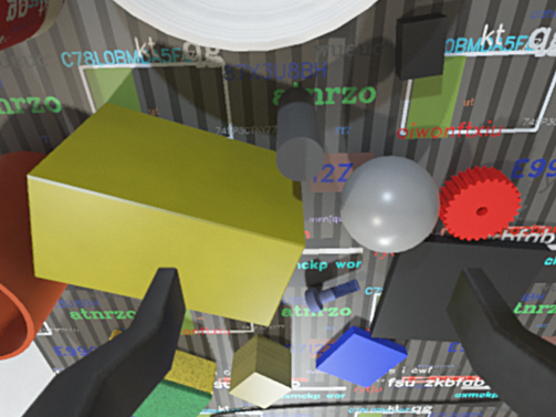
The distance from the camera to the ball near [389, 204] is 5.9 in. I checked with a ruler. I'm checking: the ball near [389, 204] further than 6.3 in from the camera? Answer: No
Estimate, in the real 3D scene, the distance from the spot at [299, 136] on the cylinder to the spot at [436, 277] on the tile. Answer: ~5.3 in
